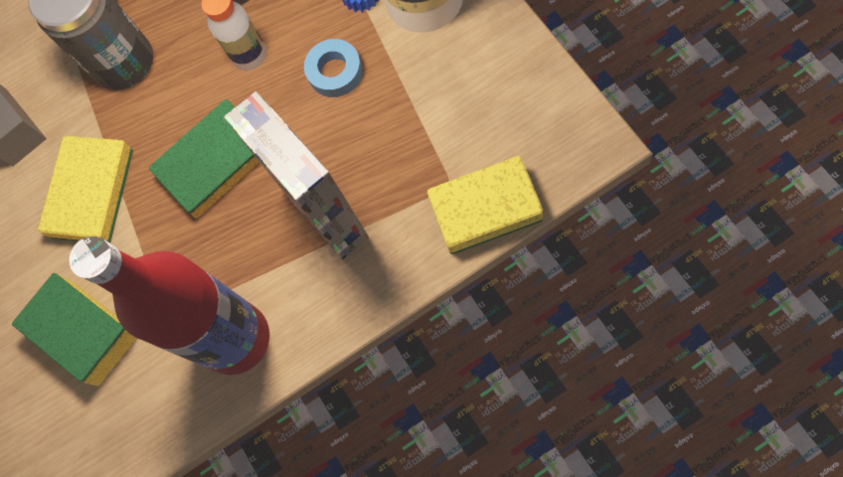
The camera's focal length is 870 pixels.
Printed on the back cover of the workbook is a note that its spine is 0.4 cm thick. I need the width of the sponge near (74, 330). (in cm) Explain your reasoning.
Depth ≈ 87.1 cm
Edge pixels: (51, 358), (97, 302)
Span in pixels = √((97 − 51)² + (358 − 302)²) = 72 px
True span = depth × span in pixels / focal length = 87.1 × 72 / 870 = 7.2 cm
